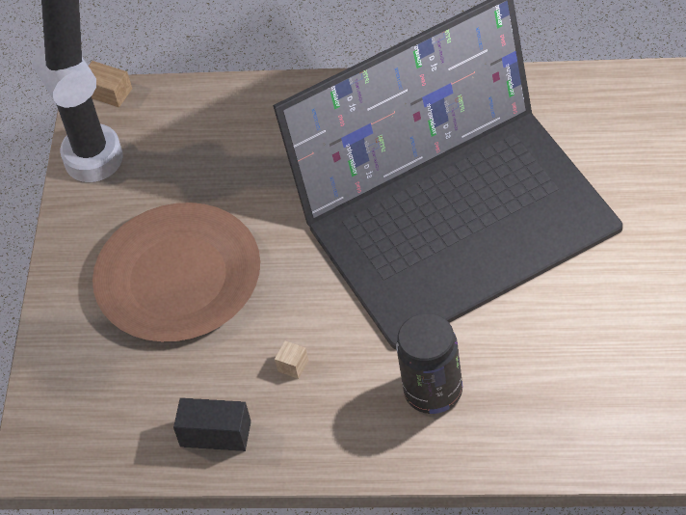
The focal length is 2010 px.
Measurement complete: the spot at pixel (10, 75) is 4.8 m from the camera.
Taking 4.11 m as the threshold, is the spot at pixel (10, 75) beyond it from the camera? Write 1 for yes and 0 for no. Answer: 1
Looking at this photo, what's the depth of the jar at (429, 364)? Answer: Around 2.99 m
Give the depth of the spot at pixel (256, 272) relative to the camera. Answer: Around 3.28 m
